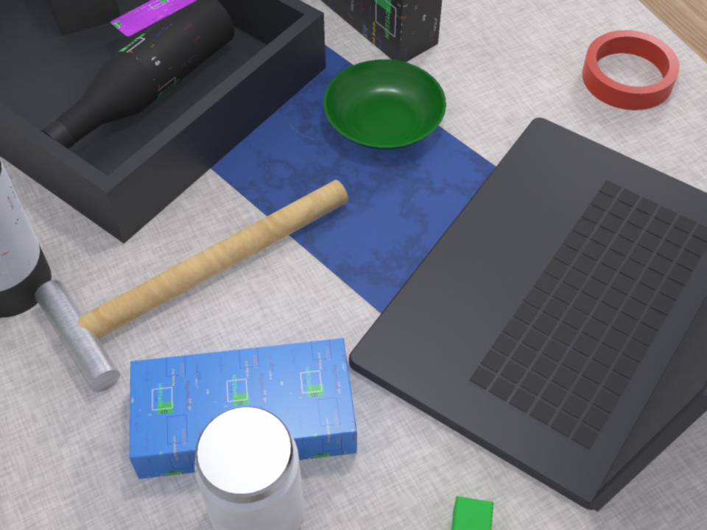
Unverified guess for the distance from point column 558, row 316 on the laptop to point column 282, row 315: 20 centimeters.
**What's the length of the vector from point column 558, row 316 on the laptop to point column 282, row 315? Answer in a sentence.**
The Euclidean distance from point column 558, row 316 on the laptop to point column 282, row 315 measures 24.3 centimeters.

